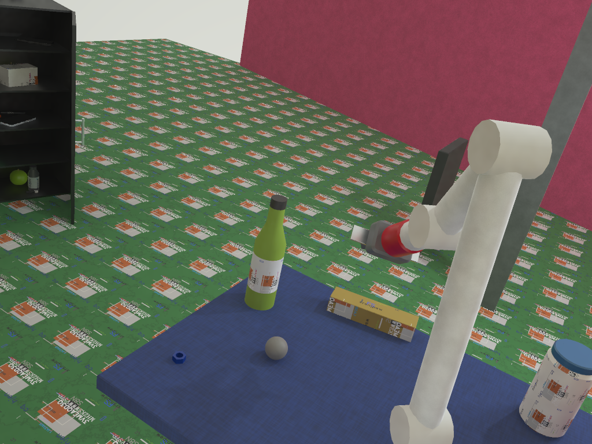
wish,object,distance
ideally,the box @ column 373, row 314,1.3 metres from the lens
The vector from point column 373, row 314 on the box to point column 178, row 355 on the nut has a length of 0.388 metres.
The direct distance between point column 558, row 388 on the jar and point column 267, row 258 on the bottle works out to 0.532 metres.
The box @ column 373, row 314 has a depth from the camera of 1.077 metres.
